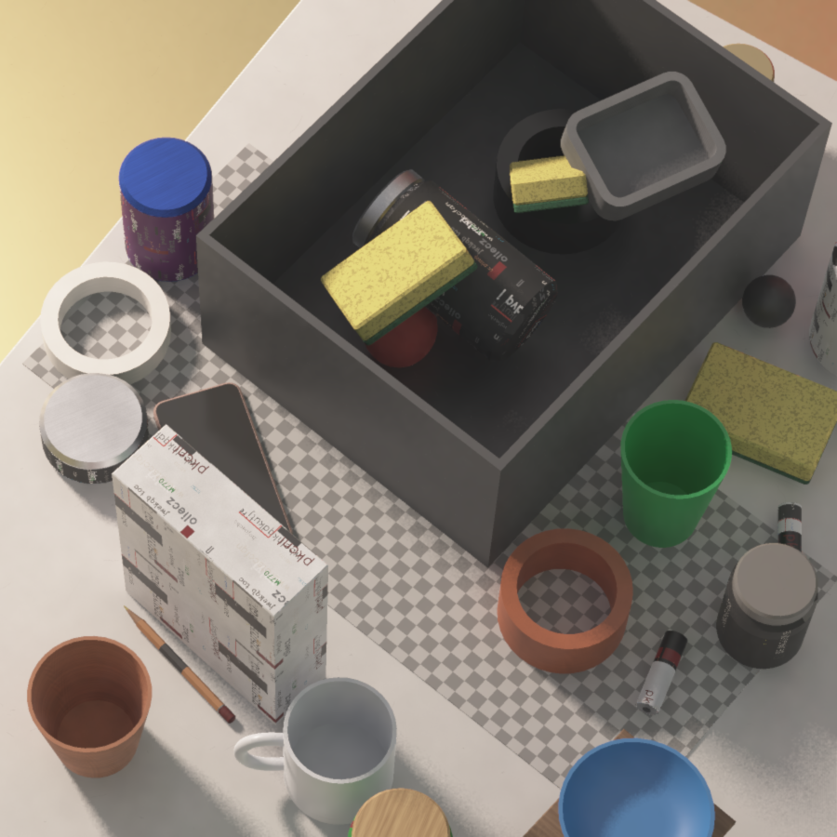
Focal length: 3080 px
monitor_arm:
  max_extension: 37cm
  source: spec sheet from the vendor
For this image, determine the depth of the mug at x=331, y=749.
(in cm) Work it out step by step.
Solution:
Real span ≈ 9.9 cm
Edge pixels: (287, 788), (387, 702)
Span in pixels = √((387 - 287)² + (788 - 702)²) = 132 px
Depth = focal length · real span / span in pixels = 3080 · 9.9 / 132 = 231.0 cm
